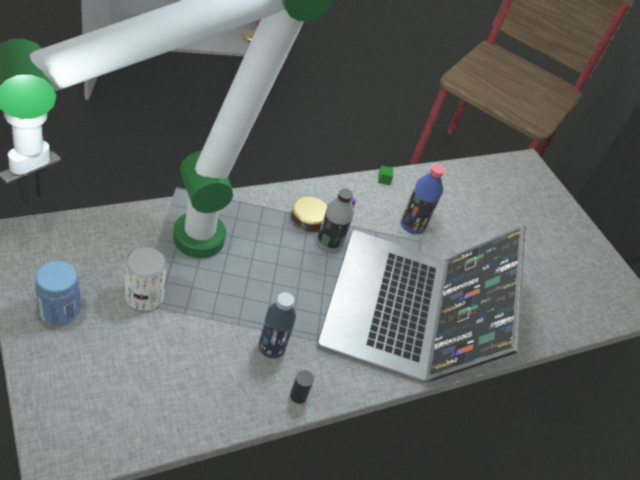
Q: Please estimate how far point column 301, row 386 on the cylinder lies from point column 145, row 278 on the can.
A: 0.34 metres
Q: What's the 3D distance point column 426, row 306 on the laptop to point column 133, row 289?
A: 0.61 metres
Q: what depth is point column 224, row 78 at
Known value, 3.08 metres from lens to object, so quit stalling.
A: 3.08 metres
